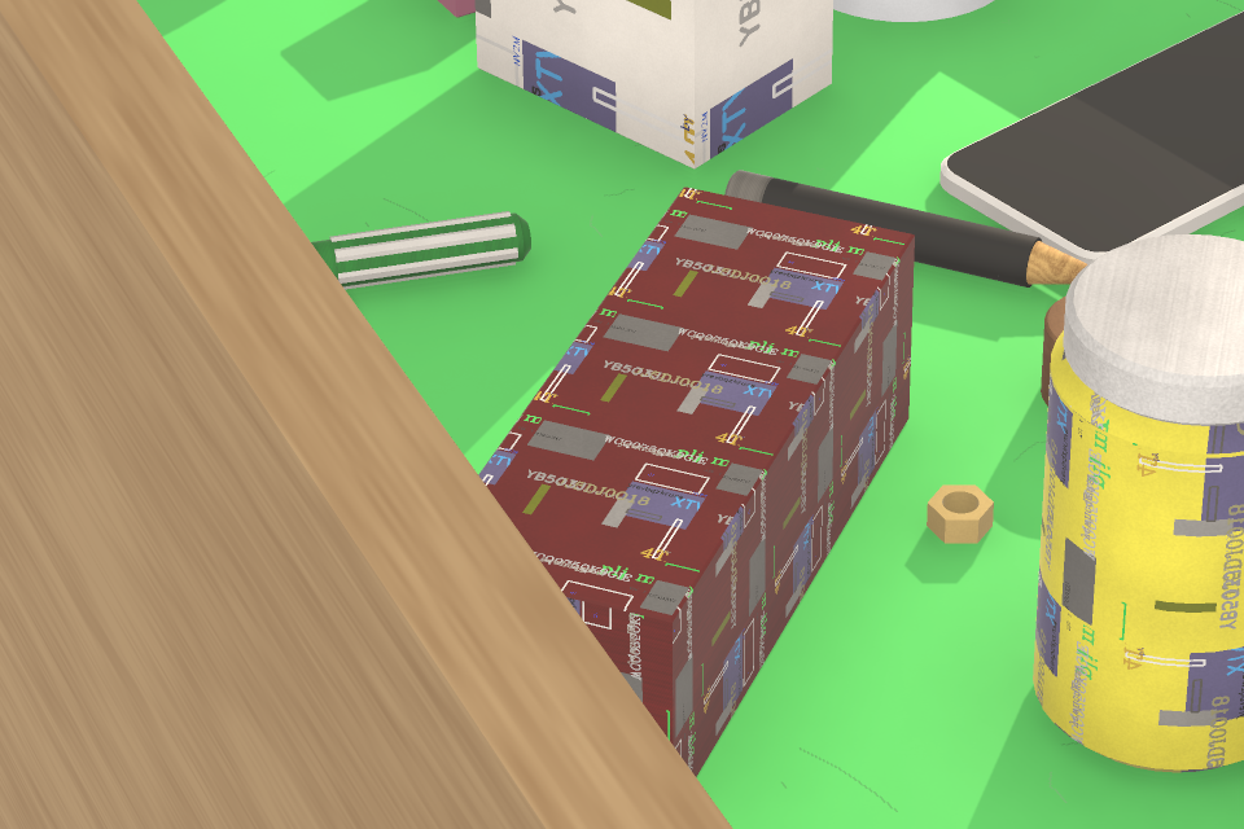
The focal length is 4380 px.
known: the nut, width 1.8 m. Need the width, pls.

I think there's been a mix-up: it looks like 1.8 cm, not 1.8 m.

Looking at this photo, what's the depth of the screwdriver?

132.3 cm from the camera.

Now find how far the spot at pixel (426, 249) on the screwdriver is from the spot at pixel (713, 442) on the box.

Somewhere around 19.8 cm.

